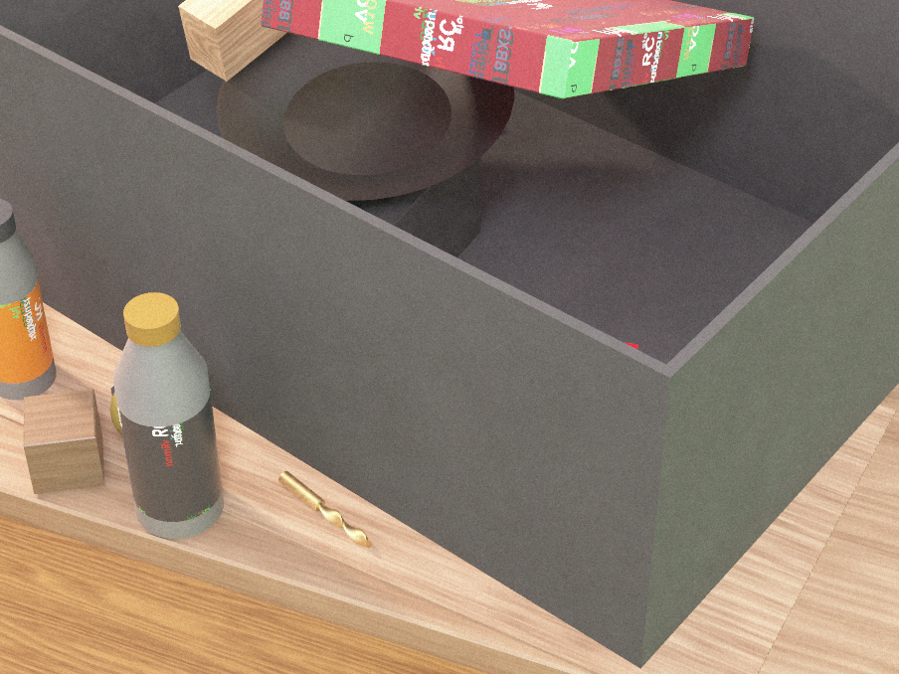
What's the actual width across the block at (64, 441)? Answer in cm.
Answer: The block at (64, 441) measures 4.6cm across.
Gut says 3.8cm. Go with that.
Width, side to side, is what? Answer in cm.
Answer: Edge to edge, the block at (64, 441) spans 4.6cm.
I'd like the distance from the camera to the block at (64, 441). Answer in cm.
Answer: The block at (64, 441) sits 109.5cm from the camera.
